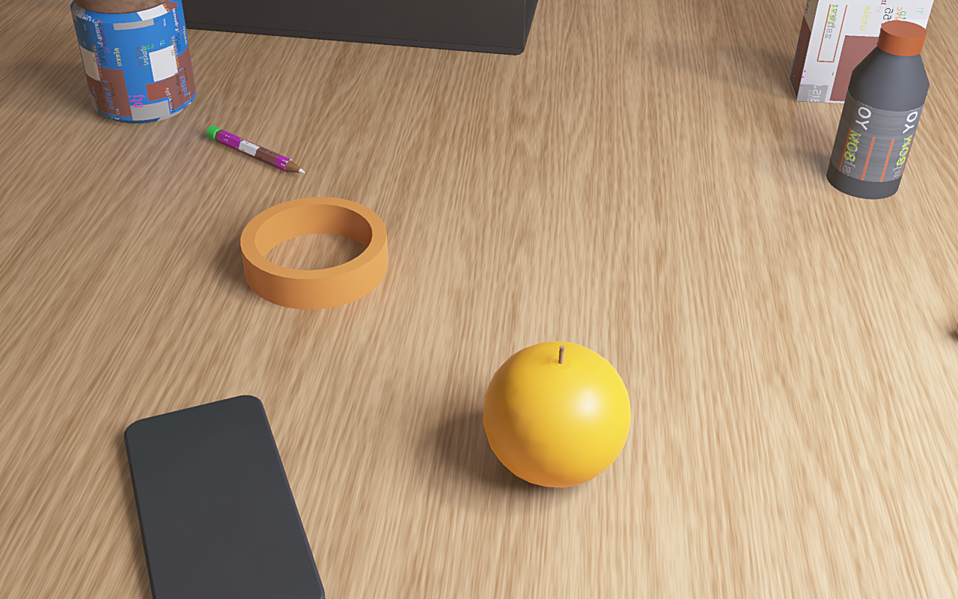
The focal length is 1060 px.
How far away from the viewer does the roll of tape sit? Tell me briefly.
It's roughly 25.9 in from the lens.
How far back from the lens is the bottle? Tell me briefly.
Looks like 29.2 in.
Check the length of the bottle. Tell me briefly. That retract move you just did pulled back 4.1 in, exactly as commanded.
Maybe 5 in.
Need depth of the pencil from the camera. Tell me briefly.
The camera is 31.9 in from the pencil.
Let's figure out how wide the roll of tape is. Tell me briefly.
Around 3.6 in, I'd say.
